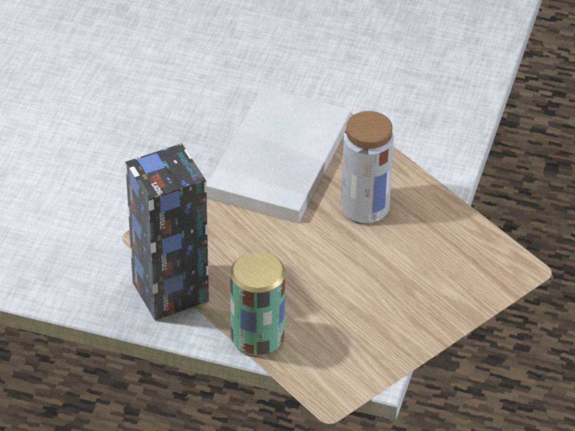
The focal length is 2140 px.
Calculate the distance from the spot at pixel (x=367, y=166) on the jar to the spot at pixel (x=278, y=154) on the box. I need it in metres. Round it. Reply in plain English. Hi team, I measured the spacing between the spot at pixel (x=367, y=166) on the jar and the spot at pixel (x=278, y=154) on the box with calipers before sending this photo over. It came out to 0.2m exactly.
Going straight from the spot at pixel (x=367, y=166) on the jar to the spot at pixel (x=278, y=154) on the box covers 0.2m.

